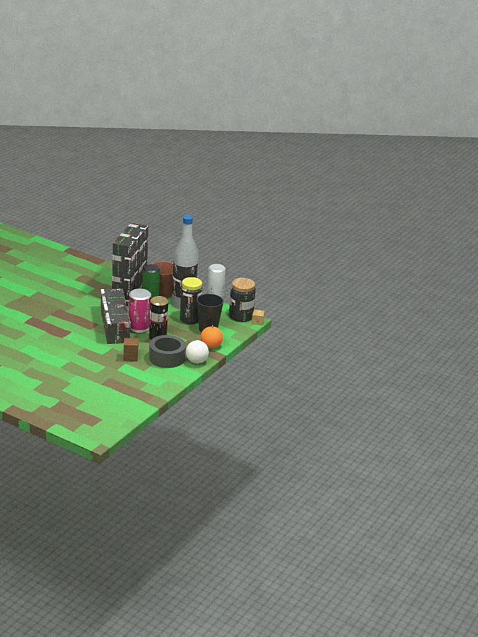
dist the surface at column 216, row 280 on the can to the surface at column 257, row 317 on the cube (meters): 0.18
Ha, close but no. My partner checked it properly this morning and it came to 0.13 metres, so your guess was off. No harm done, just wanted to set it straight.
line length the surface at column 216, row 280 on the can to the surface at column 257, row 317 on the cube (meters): 0.13
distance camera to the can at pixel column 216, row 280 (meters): 2.77
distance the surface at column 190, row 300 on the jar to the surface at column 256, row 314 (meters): 0.16
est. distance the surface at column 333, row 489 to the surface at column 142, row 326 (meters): 0.71
